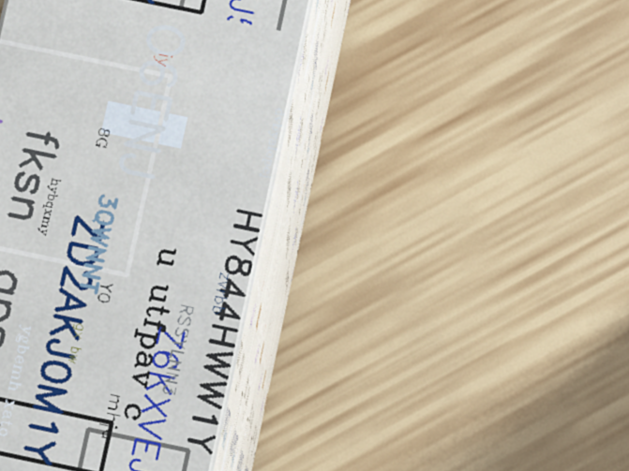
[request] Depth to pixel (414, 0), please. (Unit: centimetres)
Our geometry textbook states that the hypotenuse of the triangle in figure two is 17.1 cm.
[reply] 74.1
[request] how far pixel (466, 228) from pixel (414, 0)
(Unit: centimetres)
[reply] 6.9
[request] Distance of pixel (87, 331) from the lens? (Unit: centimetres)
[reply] 41.6
